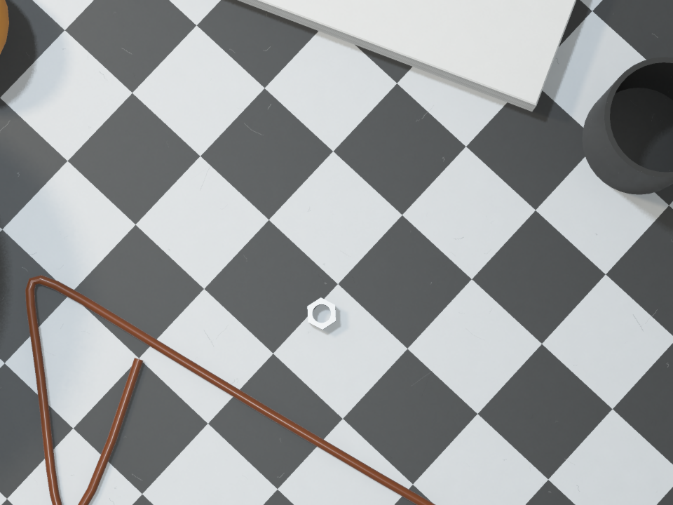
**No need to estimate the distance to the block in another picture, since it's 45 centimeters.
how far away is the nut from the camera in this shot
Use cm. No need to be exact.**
I'd say 87 centimeters.

